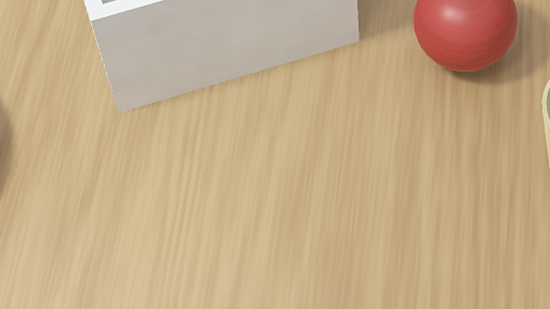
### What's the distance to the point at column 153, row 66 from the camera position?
1.121 m

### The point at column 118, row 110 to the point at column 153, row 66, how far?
0.055 m

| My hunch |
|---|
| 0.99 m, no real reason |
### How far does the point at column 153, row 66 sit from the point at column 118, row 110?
0.055 m

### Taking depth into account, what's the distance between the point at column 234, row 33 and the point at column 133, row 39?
0.081 m

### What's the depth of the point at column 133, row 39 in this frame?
1.086 m

